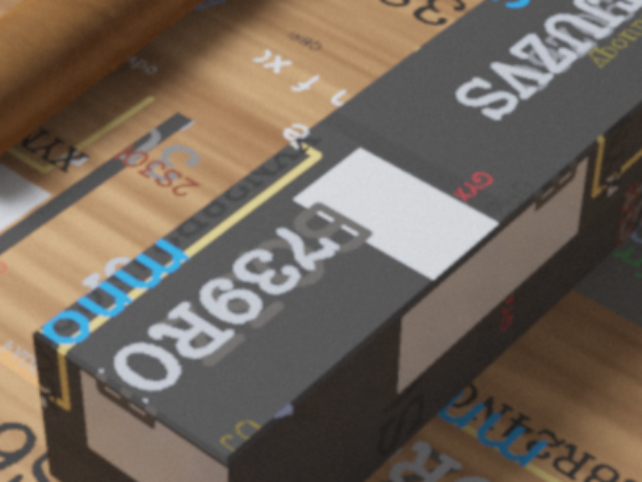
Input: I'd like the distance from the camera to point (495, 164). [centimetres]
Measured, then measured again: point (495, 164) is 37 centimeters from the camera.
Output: 37
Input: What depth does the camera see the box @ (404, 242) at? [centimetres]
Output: 35.3
